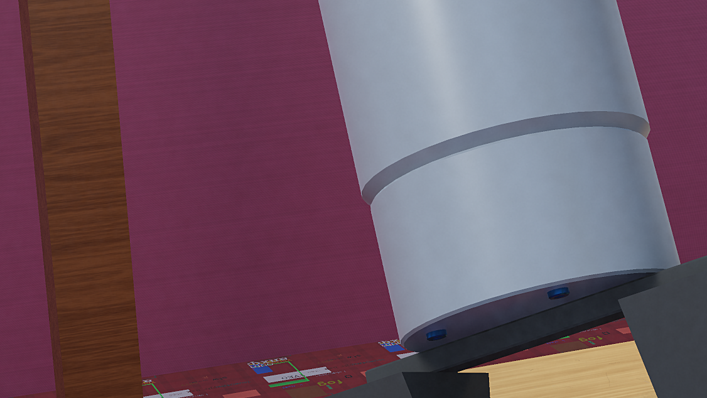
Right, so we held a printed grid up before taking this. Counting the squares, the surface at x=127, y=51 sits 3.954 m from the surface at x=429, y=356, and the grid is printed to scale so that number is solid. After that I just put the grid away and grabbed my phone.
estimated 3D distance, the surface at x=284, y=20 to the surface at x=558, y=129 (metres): 4.07
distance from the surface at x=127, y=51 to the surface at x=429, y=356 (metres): 3.954
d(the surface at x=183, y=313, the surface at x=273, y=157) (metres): 0.465
